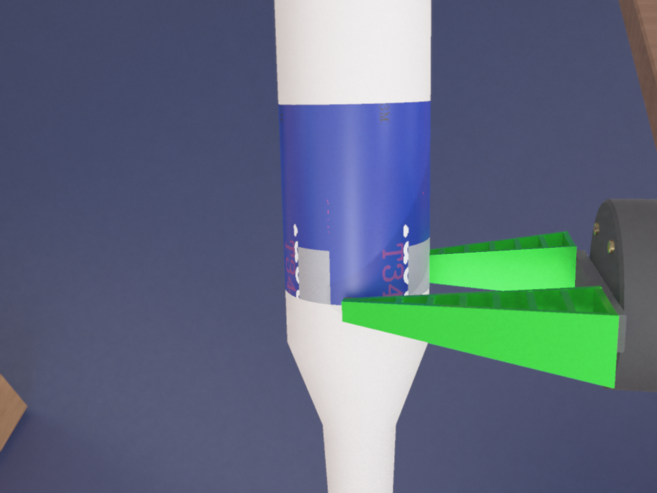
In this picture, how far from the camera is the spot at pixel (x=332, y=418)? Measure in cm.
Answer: Roughly 29.9 cm.
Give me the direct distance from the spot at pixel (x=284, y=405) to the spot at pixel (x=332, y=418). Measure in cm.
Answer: About 78.6 cm, straight-line.
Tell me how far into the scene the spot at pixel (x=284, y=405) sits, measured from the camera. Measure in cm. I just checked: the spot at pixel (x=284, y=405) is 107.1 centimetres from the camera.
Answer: That's 107.1 cm.
